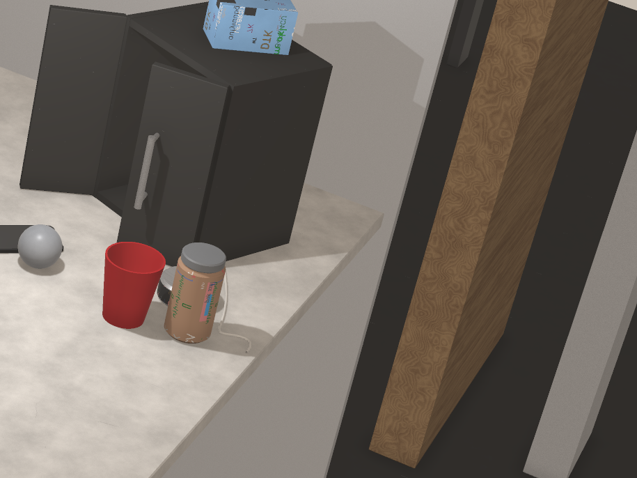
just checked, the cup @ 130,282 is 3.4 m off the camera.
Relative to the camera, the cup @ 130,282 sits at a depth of 3.4 m.
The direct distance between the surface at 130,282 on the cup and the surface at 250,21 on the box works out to 0.55 m.
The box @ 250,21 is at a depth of 3.62 m.
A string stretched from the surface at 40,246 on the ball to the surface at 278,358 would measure 0.96 m.
